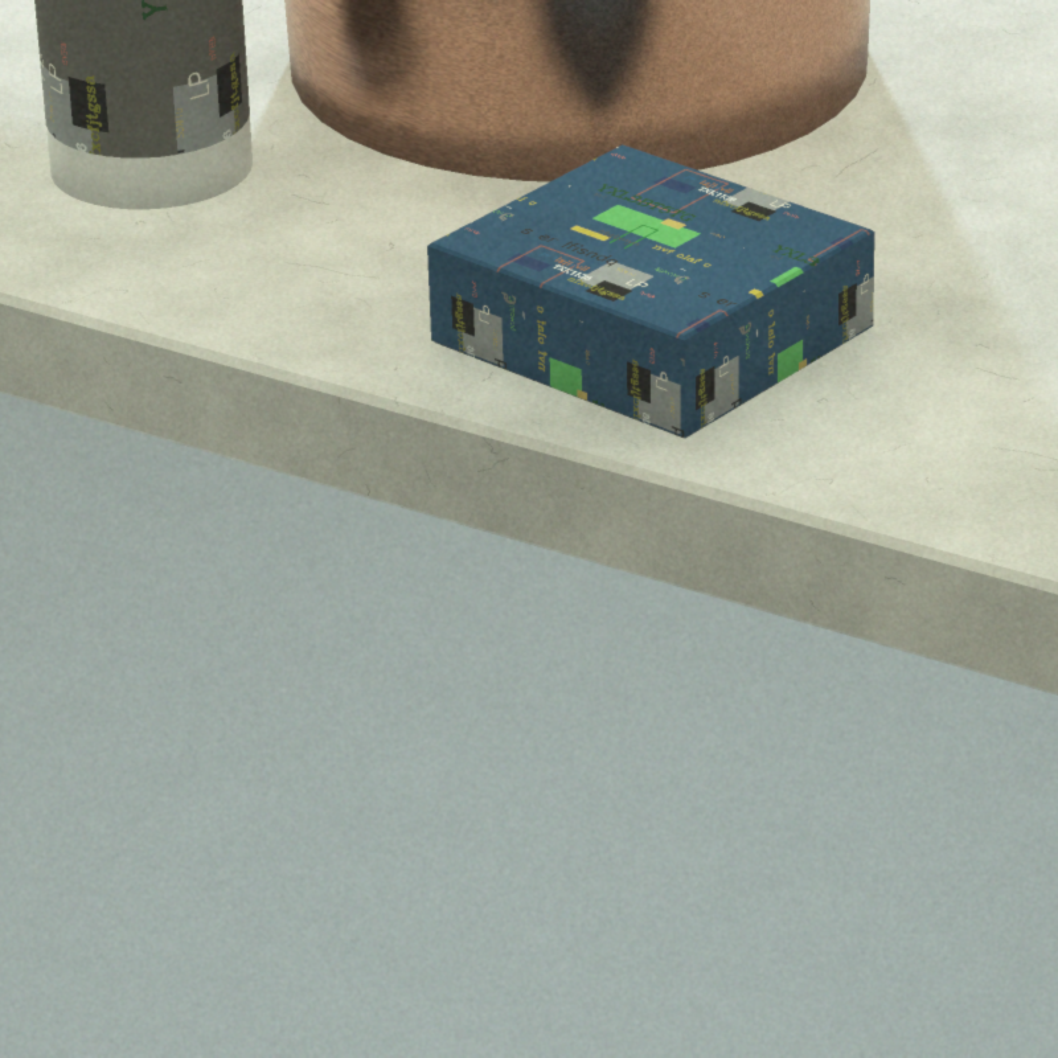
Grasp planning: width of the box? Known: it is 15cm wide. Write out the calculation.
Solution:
True span = 15.0 cm (given)
Answer: 15.0 cm
